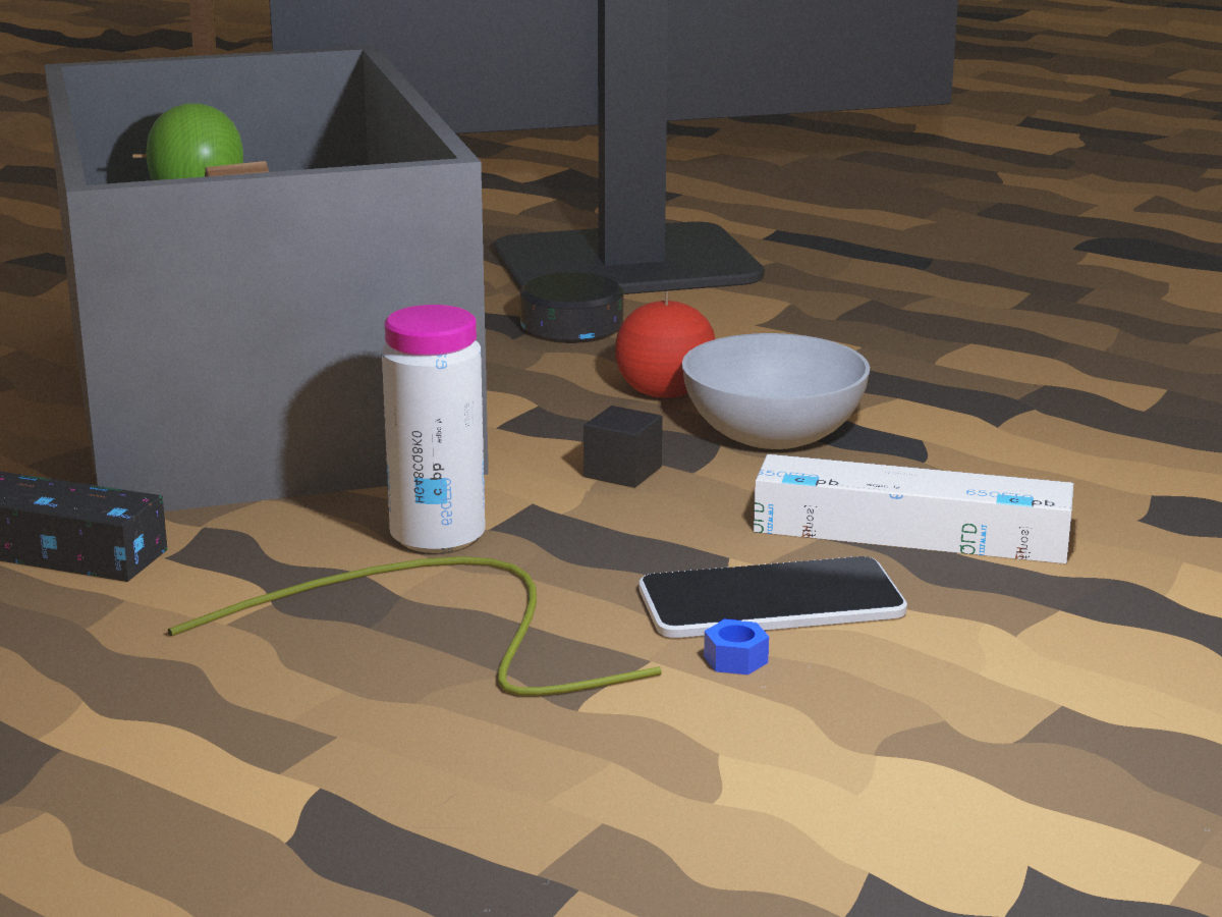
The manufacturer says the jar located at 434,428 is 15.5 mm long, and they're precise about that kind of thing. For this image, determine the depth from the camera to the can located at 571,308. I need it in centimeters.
162.7 centimeters
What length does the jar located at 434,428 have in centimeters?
It looks closer to 15.5 centimeters, so I'd double-check that 15.5 mm.
